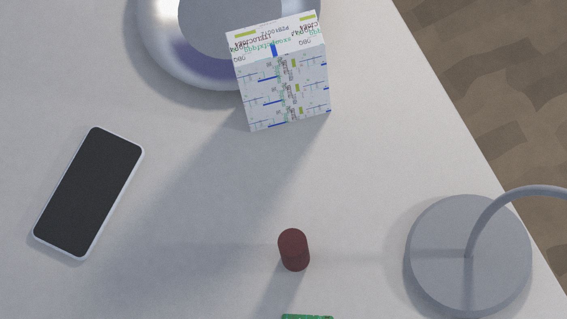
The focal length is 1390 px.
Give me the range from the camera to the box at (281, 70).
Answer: 1.36 metres.
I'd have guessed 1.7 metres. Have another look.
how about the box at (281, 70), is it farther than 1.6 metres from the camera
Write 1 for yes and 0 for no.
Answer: 0
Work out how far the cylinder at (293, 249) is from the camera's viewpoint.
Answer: 1.39 metres.
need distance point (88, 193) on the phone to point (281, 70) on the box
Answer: 0.27 metres.
